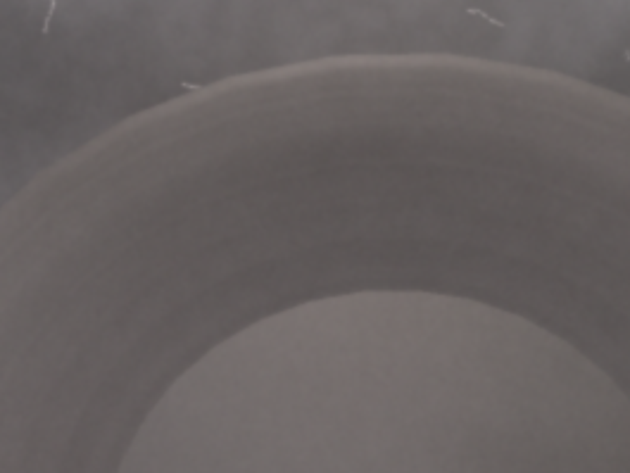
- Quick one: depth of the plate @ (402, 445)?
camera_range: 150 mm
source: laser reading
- 150 mm
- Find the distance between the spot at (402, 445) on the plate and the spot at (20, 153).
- 83 mm
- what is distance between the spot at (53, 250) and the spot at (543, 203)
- 77 mm
